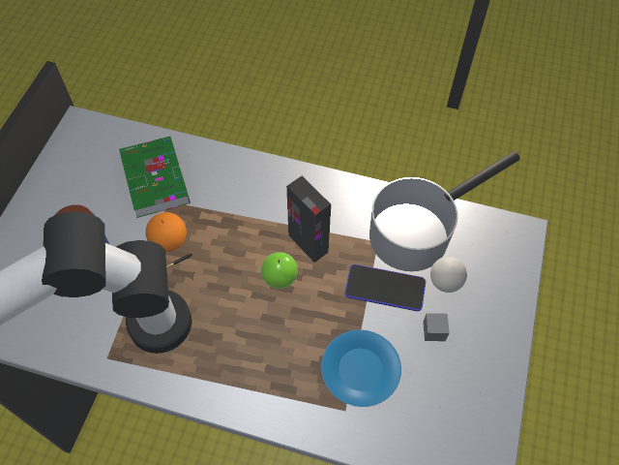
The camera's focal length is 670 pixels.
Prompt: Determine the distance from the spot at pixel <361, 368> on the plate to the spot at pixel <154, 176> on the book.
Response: Roughly 603 mm.

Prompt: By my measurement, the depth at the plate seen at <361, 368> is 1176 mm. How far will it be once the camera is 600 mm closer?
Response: That comes to 576 mm.

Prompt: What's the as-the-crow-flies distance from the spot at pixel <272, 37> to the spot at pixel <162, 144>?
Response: 1582 mm

